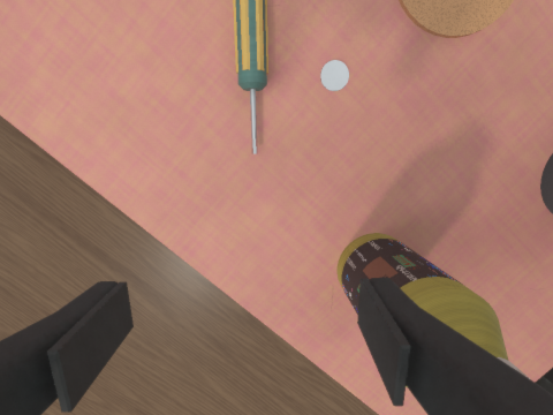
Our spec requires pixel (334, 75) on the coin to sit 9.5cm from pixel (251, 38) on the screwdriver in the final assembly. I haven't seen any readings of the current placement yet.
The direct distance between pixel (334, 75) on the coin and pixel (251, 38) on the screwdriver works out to 6.1cm.
